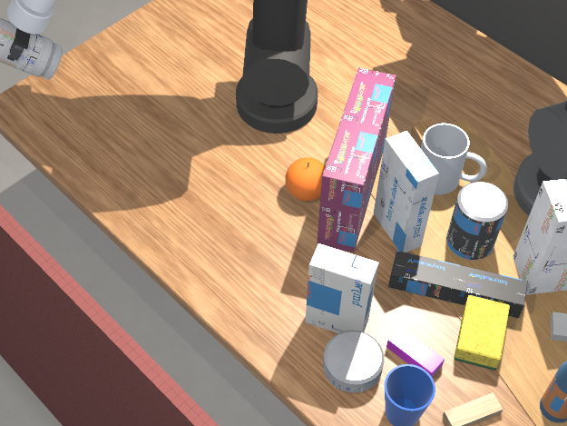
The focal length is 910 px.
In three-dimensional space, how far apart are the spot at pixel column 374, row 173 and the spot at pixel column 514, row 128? Around 0.3 metres.
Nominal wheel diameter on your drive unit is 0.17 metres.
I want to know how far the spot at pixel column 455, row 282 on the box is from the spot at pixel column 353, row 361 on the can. Around 0.2 metres.
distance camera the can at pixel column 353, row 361 Around 1.27 metres.
